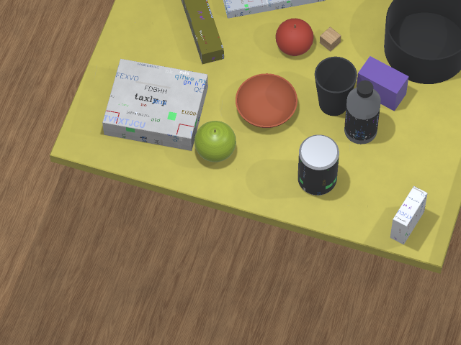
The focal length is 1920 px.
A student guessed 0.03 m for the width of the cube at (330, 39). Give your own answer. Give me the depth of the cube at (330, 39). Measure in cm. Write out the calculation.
True size ≈ 3.5 cm
Edges: (323, 45), (336, 32)
Size in pixels = sqrt((336 - 323)^2 + (45 - 32)^2) = 18 px
Depth = focal length * true size / size in pixels = 1920 * 3.5 / 18 = 373.3 cm
